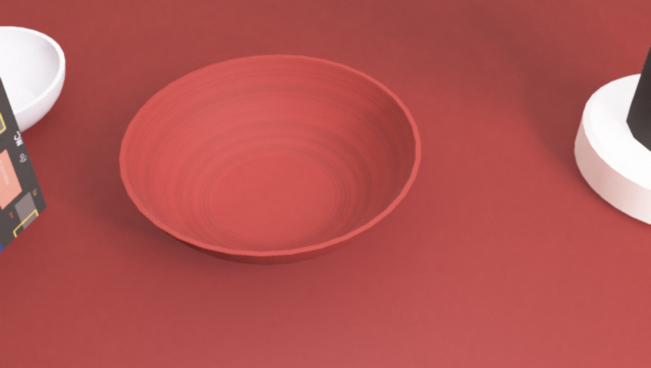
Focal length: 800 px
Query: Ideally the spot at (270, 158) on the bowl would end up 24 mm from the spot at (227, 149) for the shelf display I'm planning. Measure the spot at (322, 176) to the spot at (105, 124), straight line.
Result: 170 mm
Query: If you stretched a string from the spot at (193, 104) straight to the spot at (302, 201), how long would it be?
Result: 102 mm
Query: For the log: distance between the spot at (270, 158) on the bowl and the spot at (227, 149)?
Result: 30 mm
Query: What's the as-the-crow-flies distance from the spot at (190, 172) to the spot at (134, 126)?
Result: 50 mm
